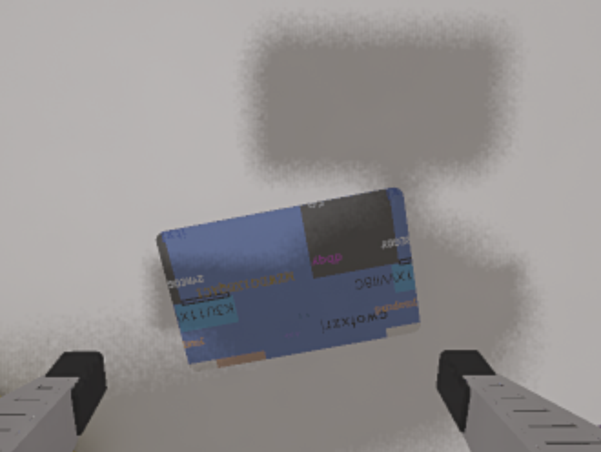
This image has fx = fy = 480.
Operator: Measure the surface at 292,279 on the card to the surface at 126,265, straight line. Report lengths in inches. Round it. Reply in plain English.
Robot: Straight-line distance, the surface at 292,279 on the card to the surface at 126,265: 2 in.
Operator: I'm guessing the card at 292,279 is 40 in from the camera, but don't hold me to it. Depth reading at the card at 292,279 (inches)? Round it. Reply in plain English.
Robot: The camera is separated from the card at 292,279 by 7 in.
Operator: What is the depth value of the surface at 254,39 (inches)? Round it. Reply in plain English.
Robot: The distance from the camera to the surface at 254,39 is 6 in.
